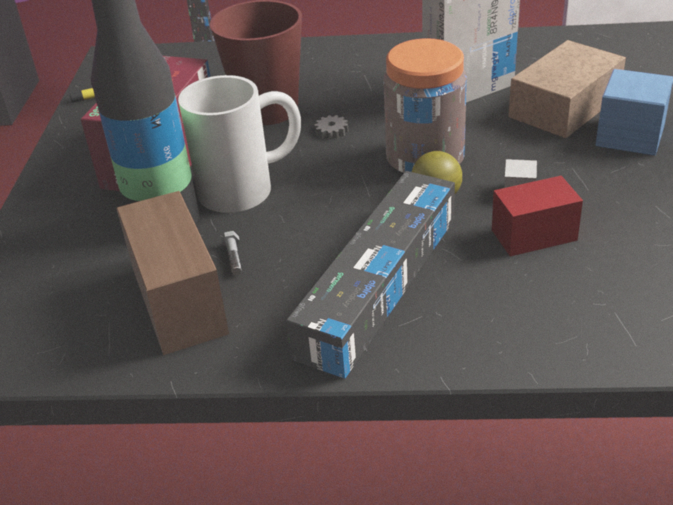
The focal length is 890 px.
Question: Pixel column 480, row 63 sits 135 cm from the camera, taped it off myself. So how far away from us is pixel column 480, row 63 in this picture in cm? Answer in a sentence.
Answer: It's 135 cm away.

